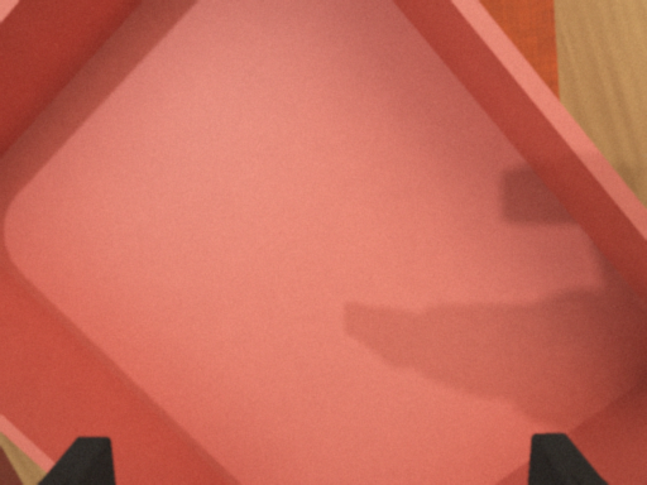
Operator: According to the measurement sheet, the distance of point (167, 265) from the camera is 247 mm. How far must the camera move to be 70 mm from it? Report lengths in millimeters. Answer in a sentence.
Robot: That comes to 177 mm.
